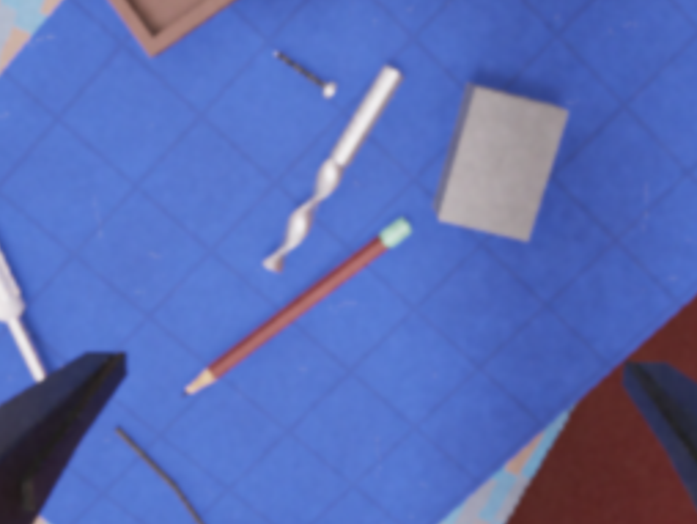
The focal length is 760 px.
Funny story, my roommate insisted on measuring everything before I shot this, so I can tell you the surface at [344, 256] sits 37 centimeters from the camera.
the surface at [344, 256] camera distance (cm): 37
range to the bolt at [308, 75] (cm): 34
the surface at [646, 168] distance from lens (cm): 36
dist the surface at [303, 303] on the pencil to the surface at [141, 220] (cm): 9
